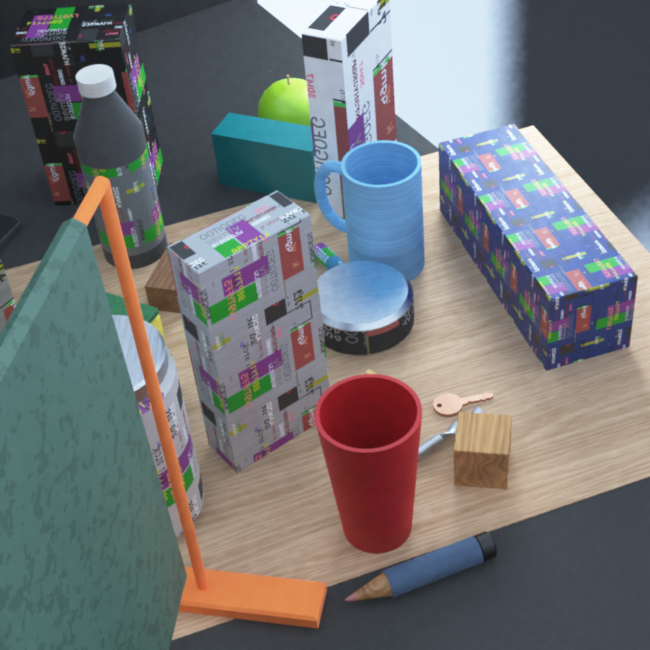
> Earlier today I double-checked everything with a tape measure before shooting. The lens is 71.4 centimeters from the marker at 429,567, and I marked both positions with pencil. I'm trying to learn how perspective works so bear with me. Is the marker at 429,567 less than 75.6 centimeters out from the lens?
yes
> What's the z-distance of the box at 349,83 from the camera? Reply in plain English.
In camera coordinates, the box at 349,83 has a depth of 91 centimeters.
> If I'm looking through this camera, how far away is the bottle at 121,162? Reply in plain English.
Seen from the camera, the bottle at 121,162 lies at a depth of 90 centimeters.
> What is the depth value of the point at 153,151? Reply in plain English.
The camera is separated from the point at 153,151 by 103.6 centimeters.
